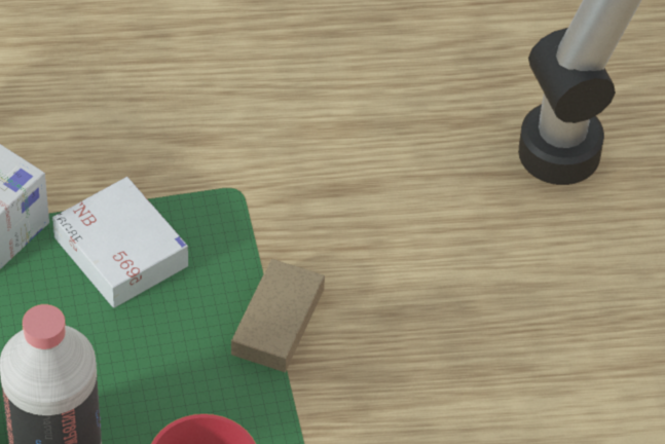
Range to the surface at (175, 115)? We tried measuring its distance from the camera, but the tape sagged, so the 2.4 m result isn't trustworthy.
Roughly 2.18 m
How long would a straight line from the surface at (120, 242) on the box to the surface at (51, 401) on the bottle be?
Roughly 0.23 m
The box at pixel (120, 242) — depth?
Roughly 2.06 m
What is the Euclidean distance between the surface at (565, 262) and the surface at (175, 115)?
Roughly 0.35 m
